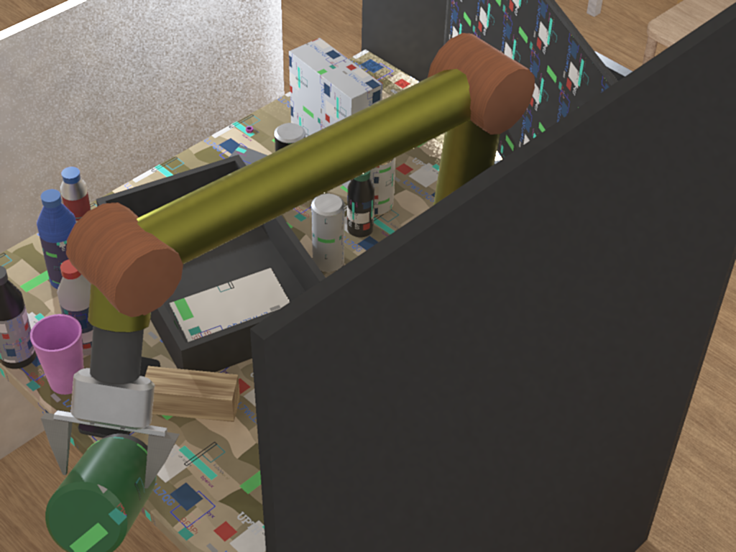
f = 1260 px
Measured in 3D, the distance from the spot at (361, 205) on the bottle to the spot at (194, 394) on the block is 46 cm.
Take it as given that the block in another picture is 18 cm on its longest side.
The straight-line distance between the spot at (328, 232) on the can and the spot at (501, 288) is 57 cm.
